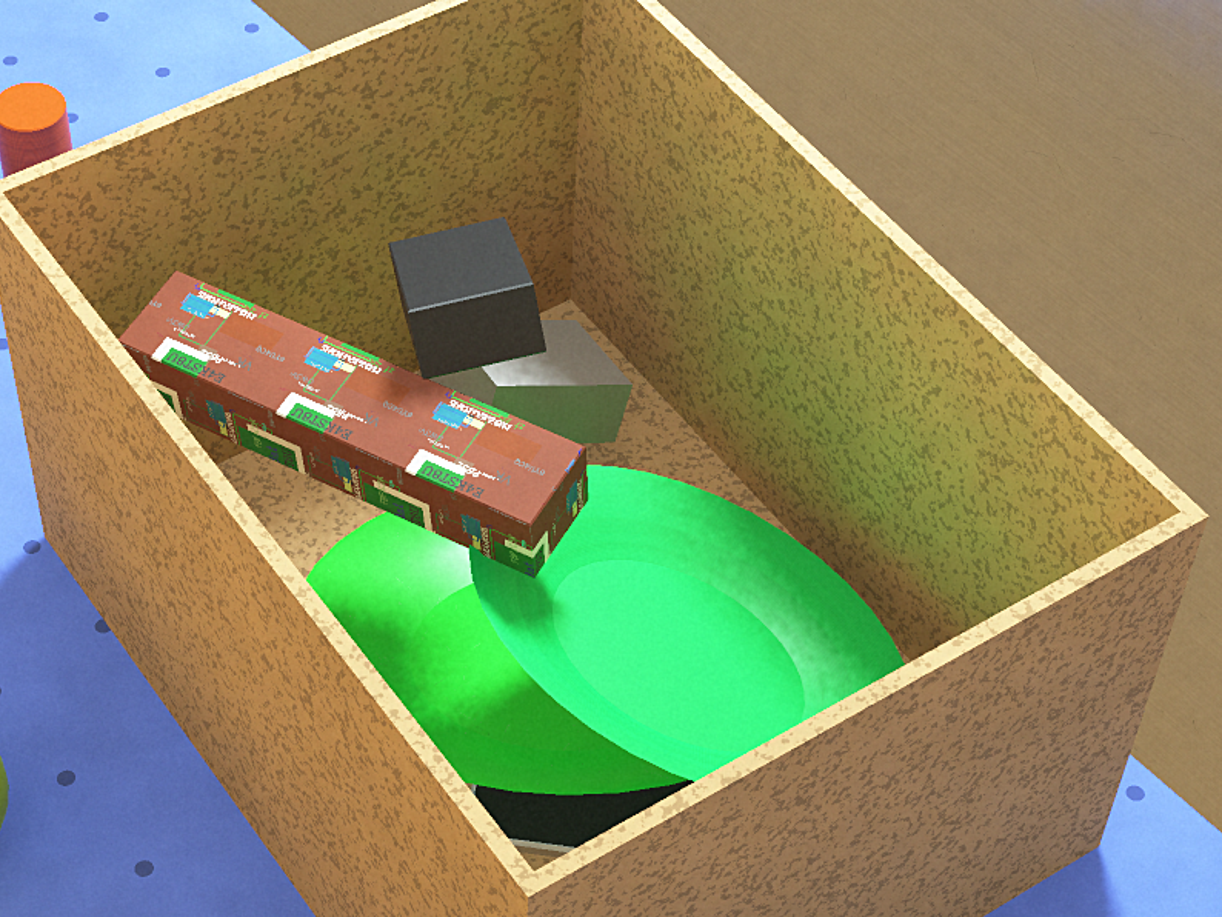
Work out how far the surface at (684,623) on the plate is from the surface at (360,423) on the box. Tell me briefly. Straight line: 16.3 cm.
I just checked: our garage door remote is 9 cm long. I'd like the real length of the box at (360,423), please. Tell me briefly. About 20.2 cm, I think.
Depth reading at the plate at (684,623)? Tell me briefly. It's roughly 112.4 cm from the lens.
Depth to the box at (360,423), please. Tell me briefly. The box at (360,423) sits about 107.5 cm away.
